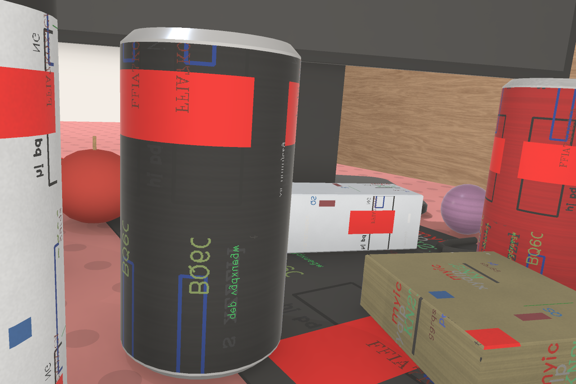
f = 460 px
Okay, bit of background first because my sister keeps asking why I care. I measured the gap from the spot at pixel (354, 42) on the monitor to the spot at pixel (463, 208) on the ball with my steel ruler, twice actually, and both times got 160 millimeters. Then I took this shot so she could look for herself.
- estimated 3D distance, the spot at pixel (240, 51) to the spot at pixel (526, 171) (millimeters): 126
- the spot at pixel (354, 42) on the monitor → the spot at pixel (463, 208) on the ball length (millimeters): 160
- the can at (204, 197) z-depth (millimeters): 111
